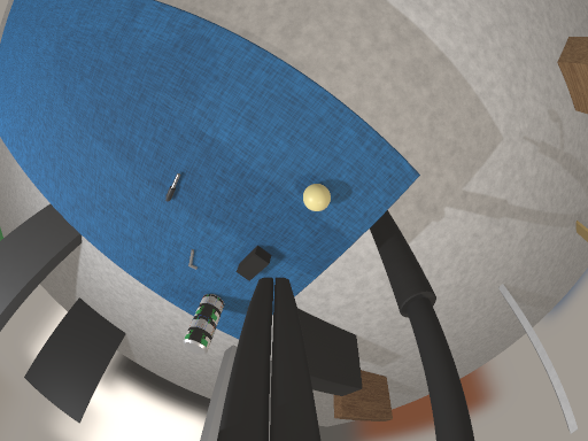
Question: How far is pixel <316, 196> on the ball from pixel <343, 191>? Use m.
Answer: Roughly 0.057 meters.

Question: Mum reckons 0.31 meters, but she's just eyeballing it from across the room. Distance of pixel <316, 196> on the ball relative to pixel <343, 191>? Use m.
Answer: Approximately 0.057 meters.

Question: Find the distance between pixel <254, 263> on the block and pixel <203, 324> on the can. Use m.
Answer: Around 0.173 meters, point to point.

